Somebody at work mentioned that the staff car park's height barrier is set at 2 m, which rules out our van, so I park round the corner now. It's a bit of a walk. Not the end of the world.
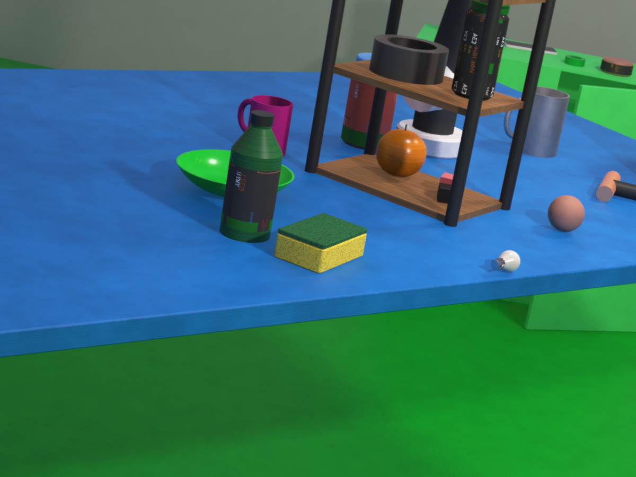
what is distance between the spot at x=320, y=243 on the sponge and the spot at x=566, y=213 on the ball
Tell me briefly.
0.5 m

